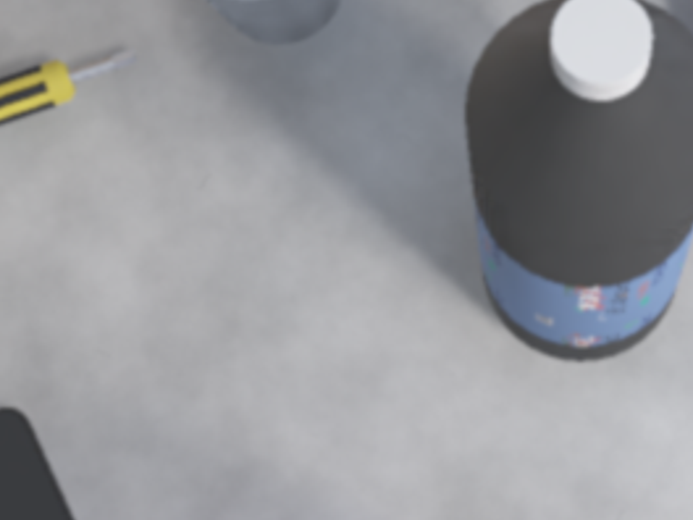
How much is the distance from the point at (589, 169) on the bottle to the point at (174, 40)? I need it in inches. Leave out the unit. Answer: 13.7
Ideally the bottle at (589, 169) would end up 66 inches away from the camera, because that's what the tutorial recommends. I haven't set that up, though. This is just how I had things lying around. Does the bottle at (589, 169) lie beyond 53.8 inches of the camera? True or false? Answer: False
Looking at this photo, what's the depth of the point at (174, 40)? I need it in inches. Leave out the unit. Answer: 37.3
